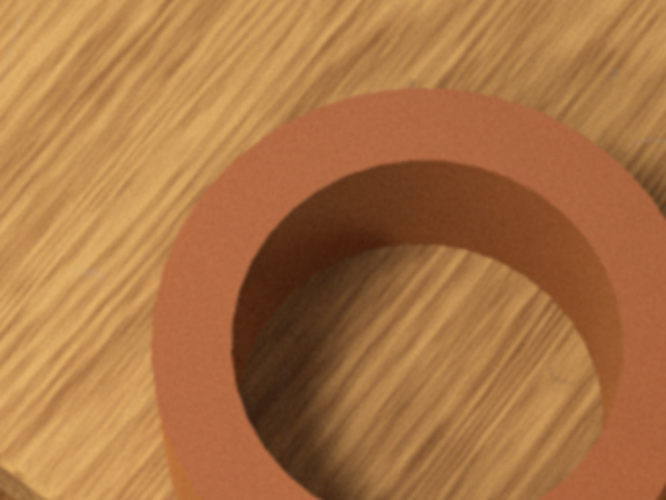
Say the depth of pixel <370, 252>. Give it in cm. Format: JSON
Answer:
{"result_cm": 67}
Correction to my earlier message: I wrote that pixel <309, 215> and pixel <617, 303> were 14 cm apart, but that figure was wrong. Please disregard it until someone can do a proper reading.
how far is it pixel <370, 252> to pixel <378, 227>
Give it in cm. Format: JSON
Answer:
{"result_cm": 1.3}
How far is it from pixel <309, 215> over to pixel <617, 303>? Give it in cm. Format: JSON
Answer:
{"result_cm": 6.5}
